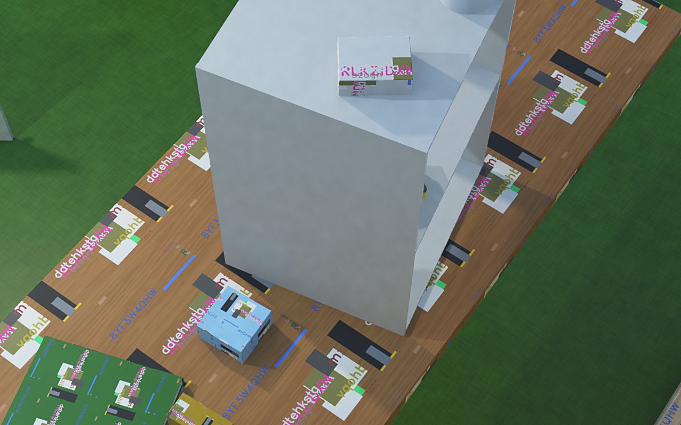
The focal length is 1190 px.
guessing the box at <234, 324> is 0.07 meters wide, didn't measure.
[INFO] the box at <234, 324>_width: 0.09 meters
